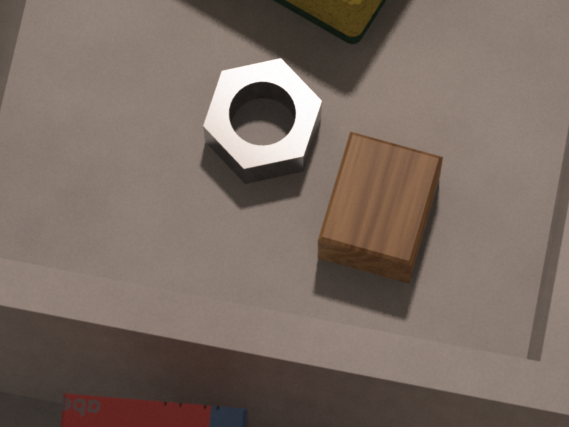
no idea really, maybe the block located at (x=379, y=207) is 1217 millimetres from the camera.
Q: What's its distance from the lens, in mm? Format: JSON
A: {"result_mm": 875}
